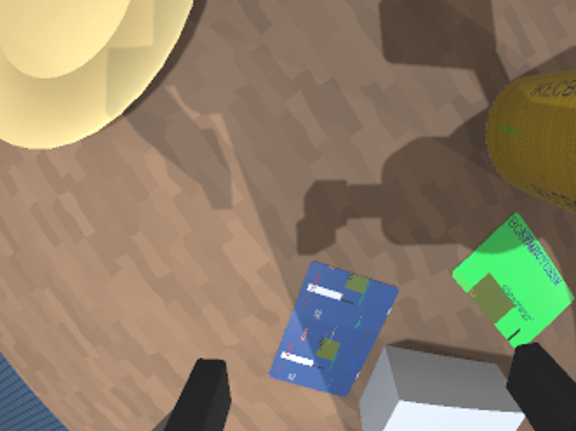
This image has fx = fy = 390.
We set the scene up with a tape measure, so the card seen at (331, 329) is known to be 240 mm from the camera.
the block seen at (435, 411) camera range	189 mm.
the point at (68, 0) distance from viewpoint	195 mm.
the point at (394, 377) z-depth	207 mm.
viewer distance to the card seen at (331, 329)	240 mm.
